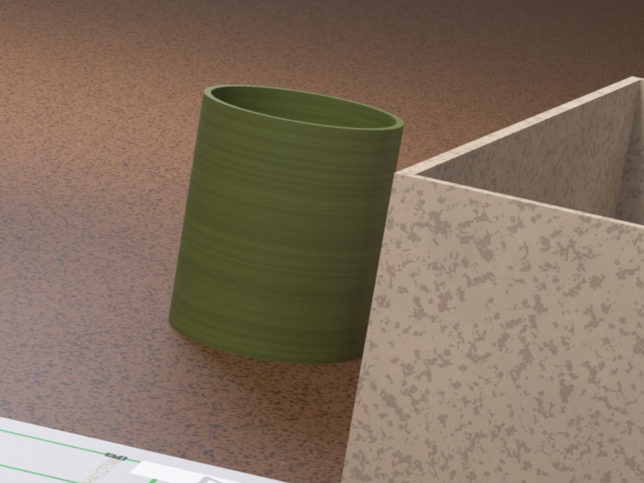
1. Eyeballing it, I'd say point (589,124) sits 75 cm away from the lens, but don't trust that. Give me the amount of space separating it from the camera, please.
103 cm
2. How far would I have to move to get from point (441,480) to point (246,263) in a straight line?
21.7 cm
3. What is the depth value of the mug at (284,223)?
97 cm
